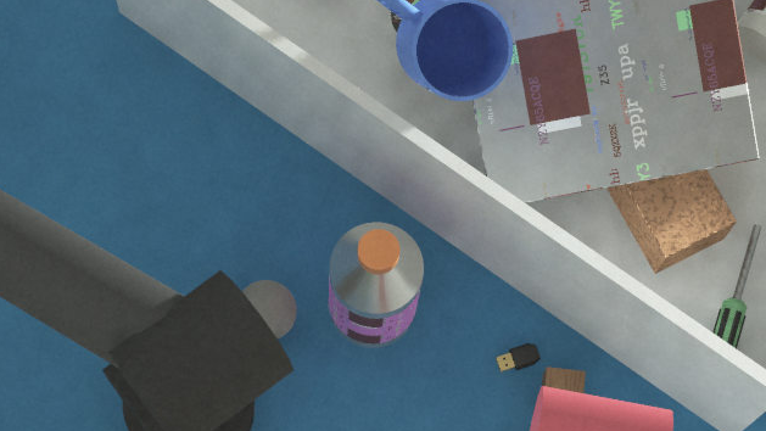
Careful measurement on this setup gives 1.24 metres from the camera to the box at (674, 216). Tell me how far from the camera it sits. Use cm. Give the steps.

Distance ≈ 124.0 cm (your figure)
There's nothing to calculate: the depth is 124.0 cm.
